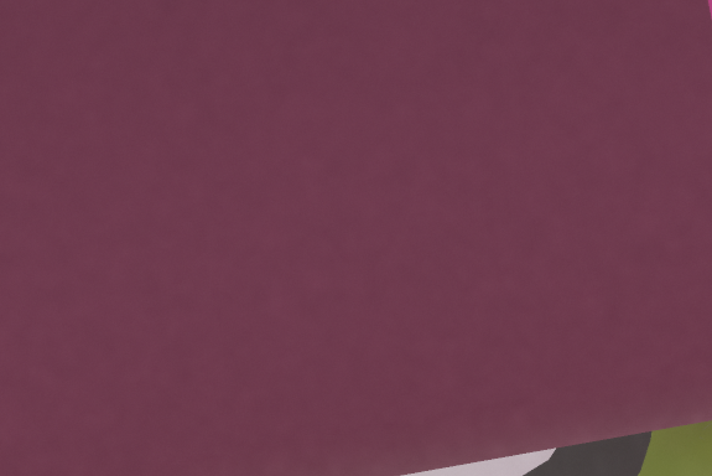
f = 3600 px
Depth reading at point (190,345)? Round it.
38 centimetres
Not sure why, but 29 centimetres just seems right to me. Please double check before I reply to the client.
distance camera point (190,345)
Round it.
38 centimetres
